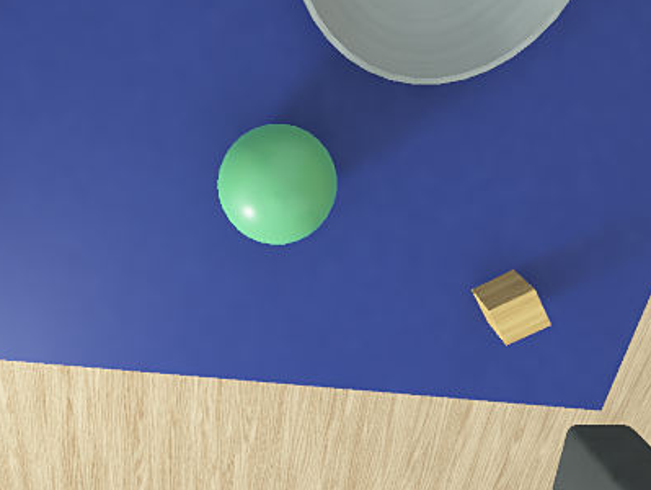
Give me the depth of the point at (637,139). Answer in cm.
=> ~33.7 centimetres
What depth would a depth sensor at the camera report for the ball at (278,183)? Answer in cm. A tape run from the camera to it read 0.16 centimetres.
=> About 25.4 centimetres, going by the photo. Is 0.16 centimetres a typo?
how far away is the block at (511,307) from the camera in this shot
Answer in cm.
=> ~33.7 centimetres
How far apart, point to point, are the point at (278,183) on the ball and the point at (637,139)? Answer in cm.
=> ~22.5 centimetres
